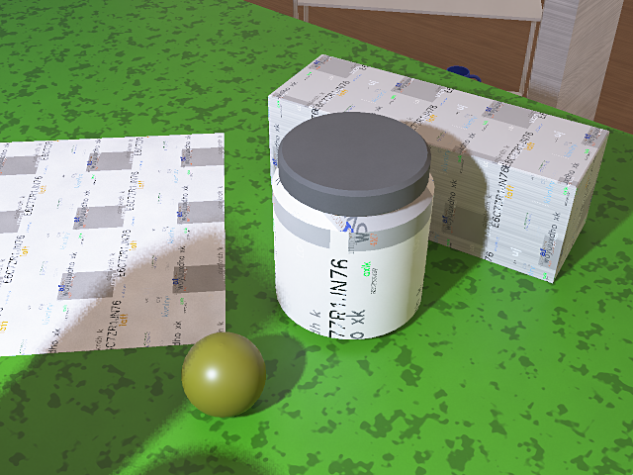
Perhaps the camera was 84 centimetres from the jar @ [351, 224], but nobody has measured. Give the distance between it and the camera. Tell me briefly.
Somewhere near 37.8 centimetres.

